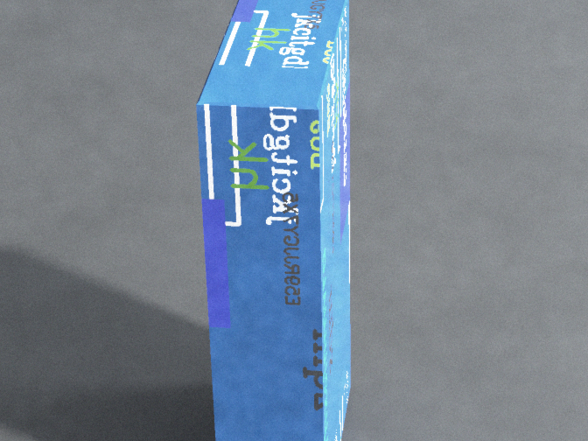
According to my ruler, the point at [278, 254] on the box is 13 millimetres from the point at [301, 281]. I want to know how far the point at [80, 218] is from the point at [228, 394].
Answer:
257 millimetres
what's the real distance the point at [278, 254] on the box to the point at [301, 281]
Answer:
13 millimetres
